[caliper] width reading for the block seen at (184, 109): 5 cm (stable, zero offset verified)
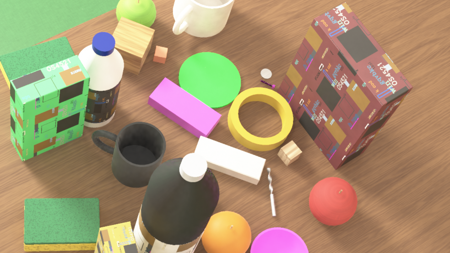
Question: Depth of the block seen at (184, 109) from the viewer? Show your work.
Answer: Physical size = 5.0 cm (given)
Endpoints: (175, 121), (192, 96)
Apparent size = √((192 − 175)² + (121 − 96)²) = 30 px
Focal length ≈ 960 px
Depth = focal length × physical size ÷ apparent size = 960 × 5.0 ÷ 30 = 160.0 cm
